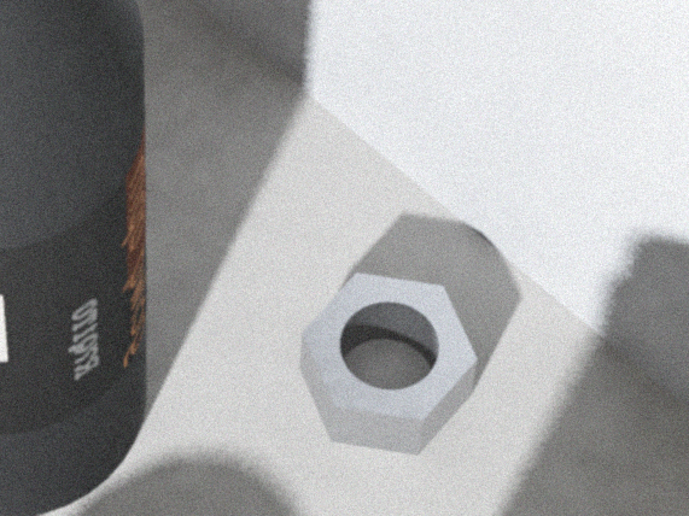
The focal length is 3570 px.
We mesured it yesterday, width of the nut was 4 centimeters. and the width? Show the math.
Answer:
Actual size ~ 4.0 cm (given)
No estimate is needed, so the answer is 4.0 cm.
